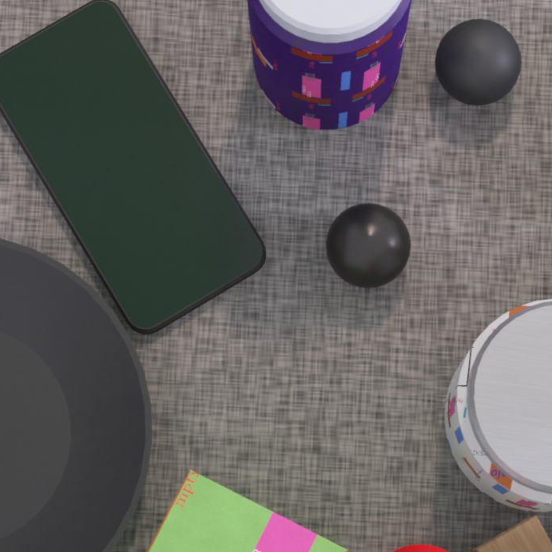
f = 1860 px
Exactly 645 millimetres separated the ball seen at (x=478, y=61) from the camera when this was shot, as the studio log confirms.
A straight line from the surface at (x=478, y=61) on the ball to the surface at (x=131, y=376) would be 162 millimetres long.
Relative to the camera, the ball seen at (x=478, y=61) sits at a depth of 645 millimetres.
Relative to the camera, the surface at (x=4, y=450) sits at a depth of 652 millimetres.
